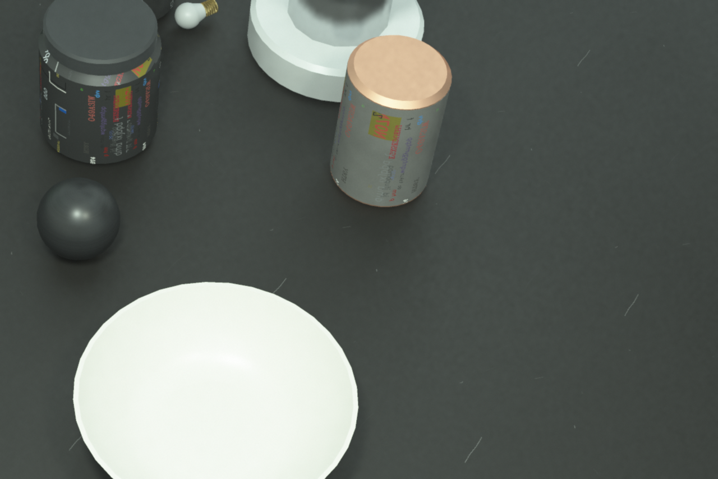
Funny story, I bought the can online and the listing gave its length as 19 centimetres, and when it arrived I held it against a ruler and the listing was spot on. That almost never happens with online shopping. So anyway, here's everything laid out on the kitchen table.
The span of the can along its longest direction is 19 centimetres.
